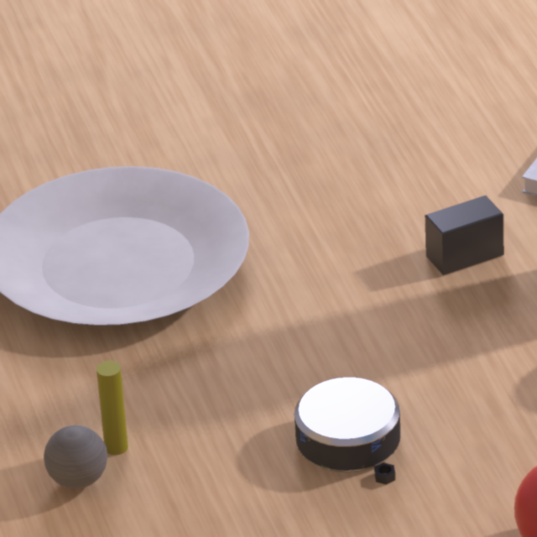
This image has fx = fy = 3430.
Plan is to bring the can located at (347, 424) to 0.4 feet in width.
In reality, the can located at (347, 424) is 0.3 feet wide.
